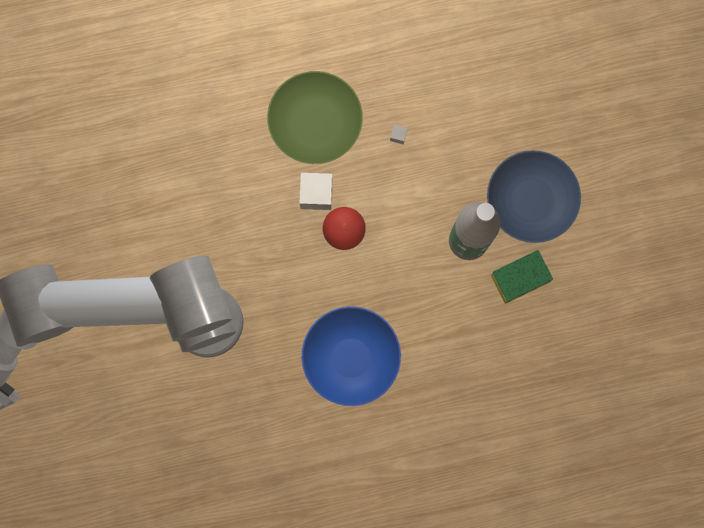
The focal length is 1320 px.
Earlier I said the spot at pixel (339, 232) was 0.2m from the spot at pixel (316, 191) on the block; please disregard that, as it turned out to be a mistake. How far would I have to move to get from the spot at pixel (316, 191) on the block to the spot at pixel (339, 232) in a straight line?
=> About 0.09m
